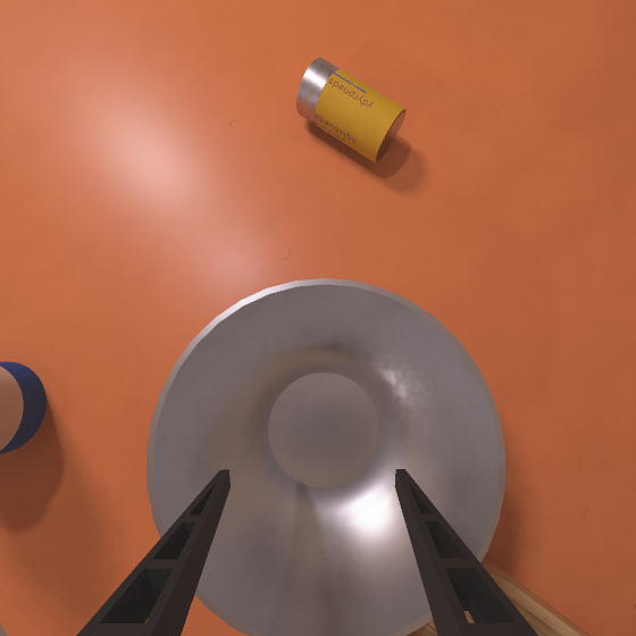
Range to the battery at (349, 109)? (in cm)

18

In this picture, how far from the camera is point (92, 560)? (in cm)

17.9

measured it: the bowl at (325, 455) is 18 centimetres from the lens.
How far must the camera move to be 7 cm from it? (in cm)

11

